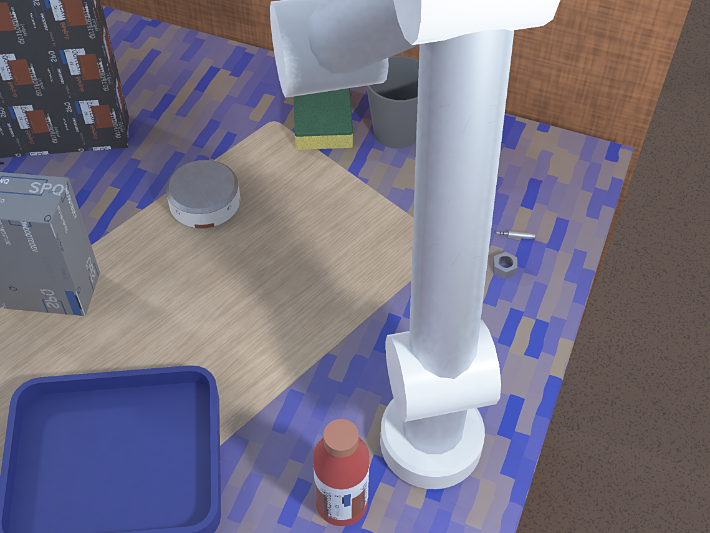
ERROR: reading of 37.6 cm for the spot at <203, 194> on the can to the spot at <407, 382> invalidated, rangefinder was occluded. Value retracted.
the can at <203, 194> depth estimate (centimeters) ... 113.1
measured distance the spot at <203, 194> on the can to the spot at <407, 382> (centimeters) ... 42.1
